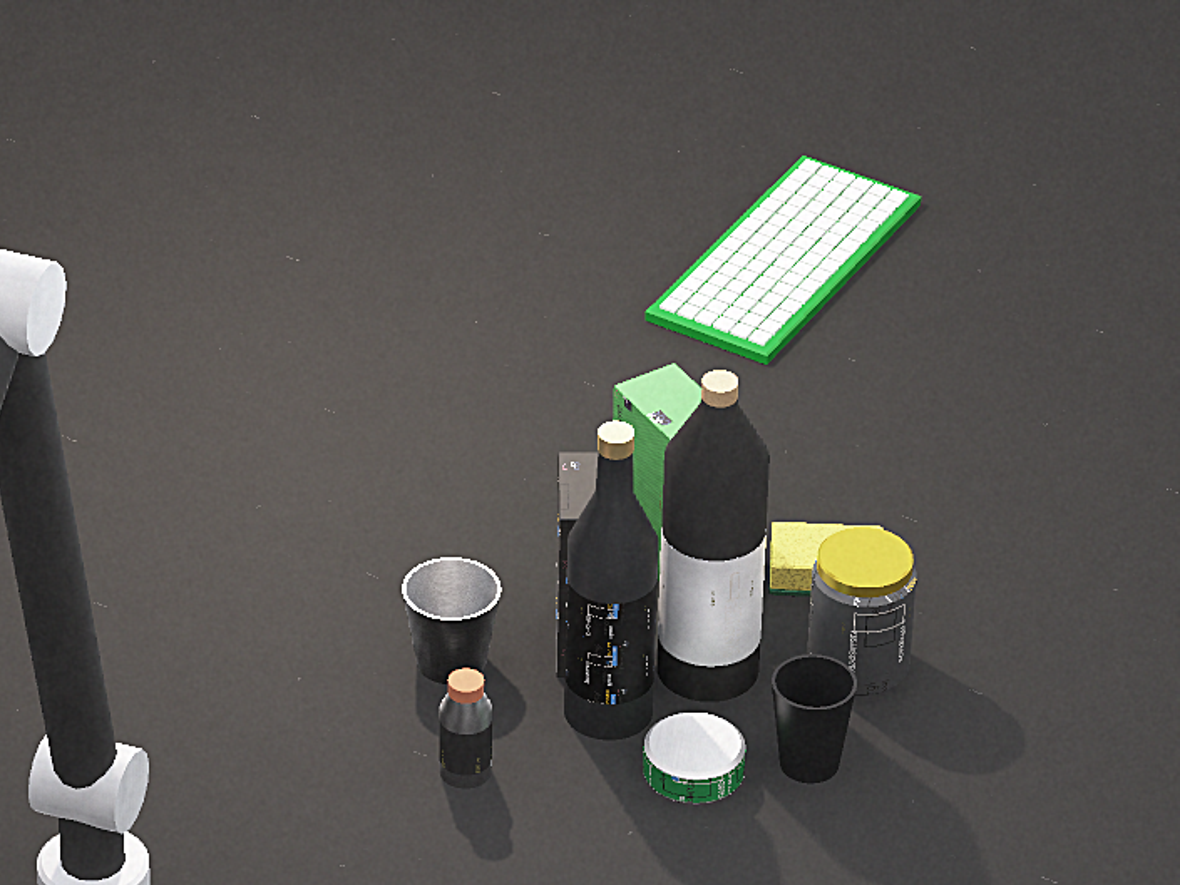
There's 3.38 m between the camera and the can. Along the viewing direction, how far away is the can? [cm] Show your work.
Depth = 338.0 cm (your figure)
So the depth is 338.0 cm.
